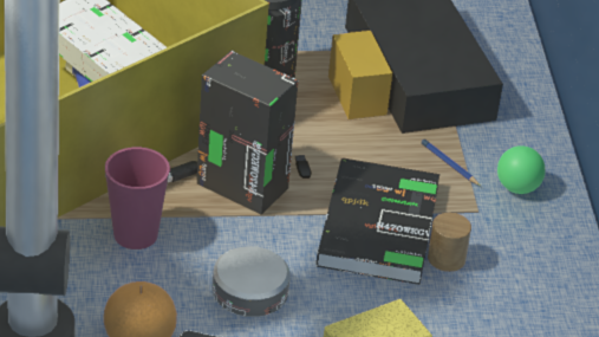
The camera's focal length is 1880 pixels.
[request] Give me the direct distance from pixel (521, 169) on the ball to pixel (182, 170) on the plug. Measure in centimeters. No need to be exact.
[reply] 40
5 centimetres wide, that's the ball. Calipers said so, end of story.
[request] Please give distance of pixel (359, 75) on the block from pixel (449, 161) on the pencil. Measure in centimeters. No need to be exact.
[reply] 14
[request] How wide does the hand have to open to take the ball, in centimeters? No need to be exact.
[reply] 5
